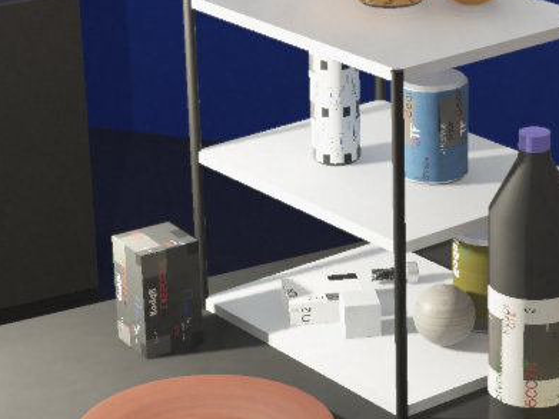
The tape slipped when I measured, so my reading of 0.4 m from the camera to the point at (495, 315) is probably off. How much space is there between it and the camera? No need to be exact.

2.1 m

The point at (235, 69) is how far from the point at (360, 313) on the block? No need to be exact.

2.7 m

